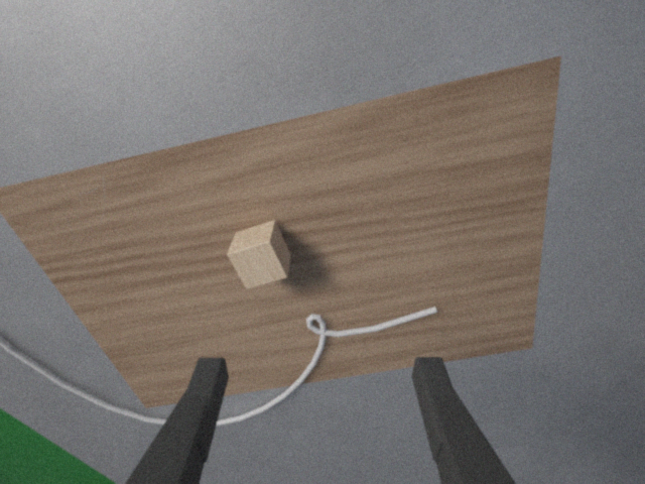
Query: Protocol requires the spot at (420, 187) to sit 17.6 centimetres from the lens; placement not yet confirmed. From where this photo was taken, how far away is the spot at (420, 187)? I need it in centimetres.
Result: 23.6 centimetres.
